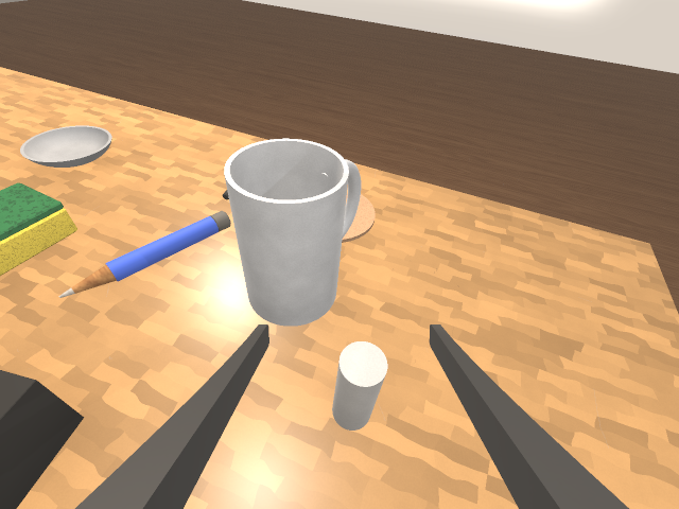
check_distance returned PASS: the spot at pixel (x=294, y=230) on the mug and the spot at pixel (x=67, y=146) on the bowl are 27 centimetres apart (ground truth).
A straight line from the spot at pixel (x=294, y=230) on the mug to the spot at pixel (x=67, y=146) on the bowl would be 27 centimetres long.
